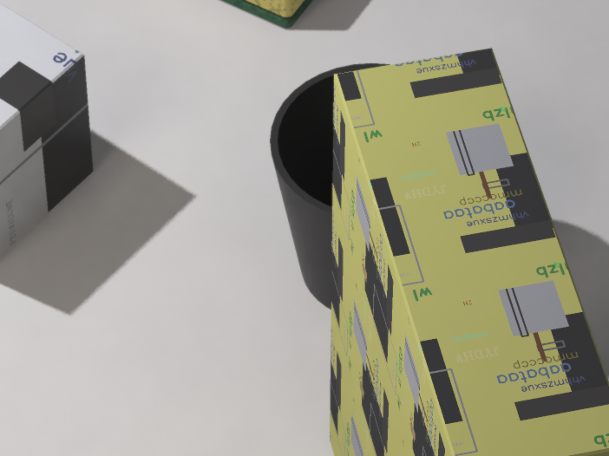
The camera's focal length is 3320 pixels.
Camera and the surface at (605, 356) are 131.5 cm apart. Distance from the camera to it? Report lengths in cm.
From what you told me, 131.5 cm.
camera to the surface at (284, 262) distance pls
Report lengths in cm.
134.5 cm from the camera.
